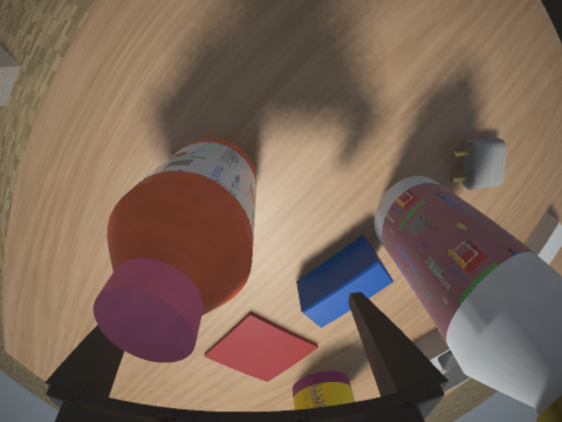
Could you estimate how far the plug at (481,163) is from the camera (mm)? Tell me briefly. Maybe 160 millimetres.
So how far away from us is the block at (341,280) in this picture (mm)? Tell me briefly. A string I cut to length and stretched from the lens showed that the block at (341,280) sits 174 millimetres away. 174 millimetres, going by the figure you gave.
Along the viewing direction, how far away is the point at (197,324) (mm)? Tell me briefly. 67 millimetres from the camera.
